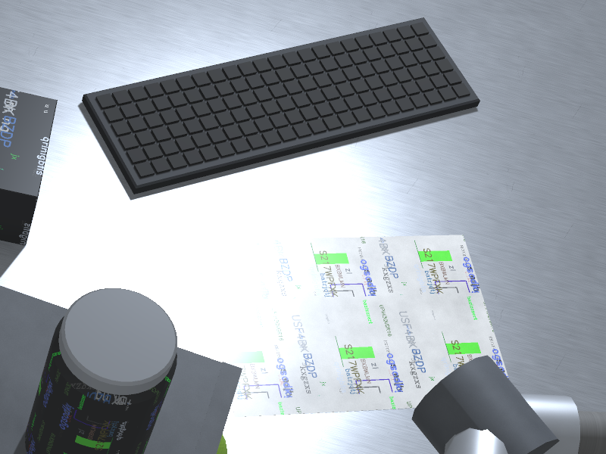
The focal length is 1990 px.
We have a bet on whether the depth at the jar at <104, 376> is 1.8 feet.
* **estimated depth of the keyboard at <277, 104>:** 7 feet.
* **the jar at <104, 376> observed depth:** 4.3 feet.
